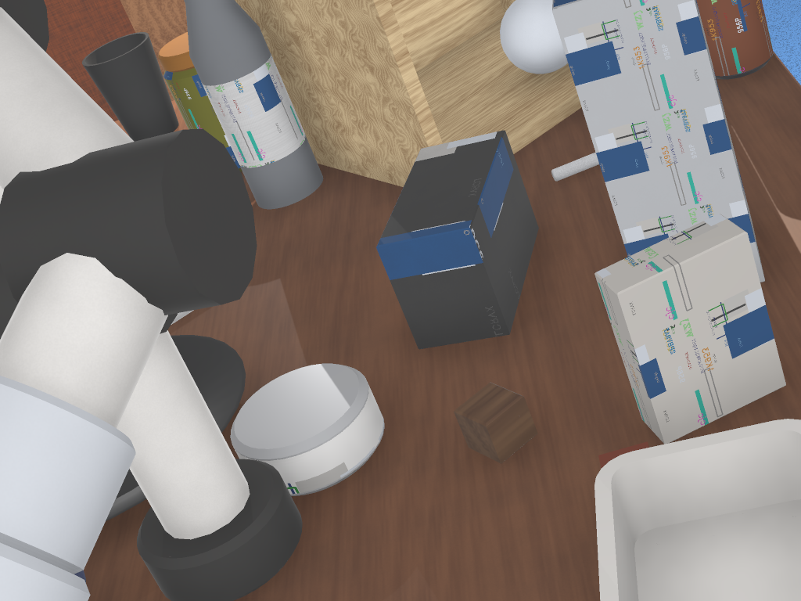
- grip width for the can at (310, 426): 7.8cm
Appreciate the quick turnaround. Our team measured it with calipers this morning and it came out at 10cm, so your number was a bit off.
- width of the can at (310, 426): 10cm
